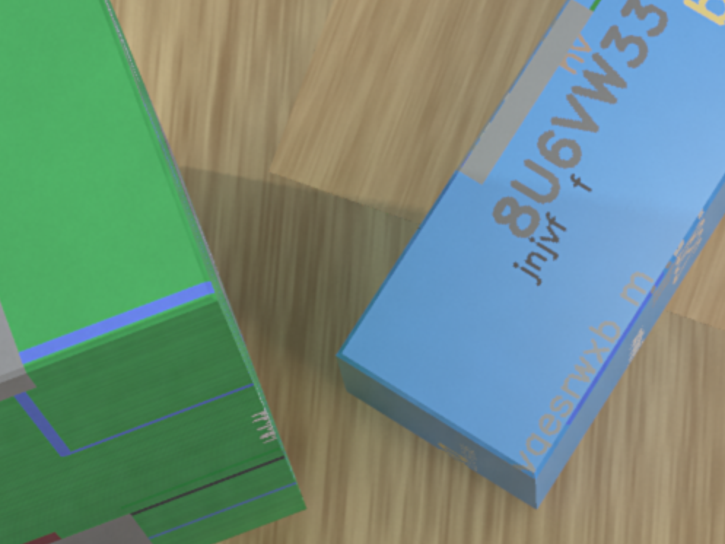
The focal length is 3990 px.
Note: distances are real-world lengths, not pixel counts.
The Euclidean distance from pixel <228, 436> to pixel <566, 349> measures 8.7 cm.
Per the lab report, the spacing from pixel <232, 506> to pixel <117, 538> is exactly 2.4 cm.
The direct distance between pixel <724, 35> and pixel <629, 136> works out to 2.5 cm.
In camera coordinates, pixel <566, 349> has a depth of 71.9 cm.
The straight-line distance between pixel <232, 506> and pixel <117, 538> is 2.4 cm.
